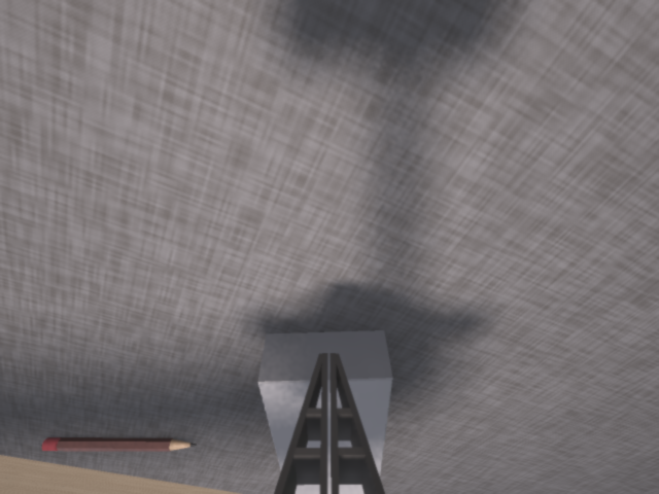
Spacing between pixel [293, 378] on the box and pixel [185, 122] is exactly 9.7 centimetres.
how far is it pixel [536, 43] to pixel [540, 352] 13.4 centimetres
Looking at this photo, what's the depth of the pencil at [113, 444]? 20 centimetres from the camera.
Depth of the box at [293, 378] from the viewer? It's 13.4 centimetres away.
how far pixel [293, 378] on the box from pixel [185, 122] I'll go with the given 9.7 centimetres.
